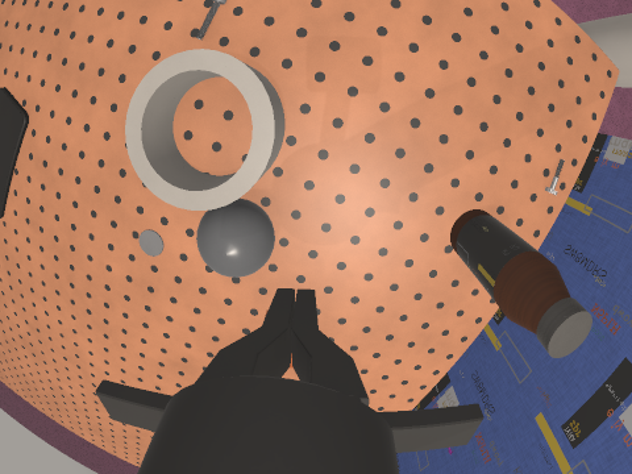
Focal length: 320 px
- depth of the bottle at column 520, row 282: 5.9 inches
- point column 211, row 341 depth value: 11.8 inches
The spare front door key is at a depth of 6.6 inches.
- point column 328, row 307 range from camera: 11 inches
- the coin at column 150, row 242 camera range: 10.2 inches
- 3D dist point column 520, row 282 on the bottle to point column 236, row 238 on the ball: 6.8 inches
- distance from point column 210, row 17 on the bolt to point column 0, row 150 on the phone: 10.9 inches
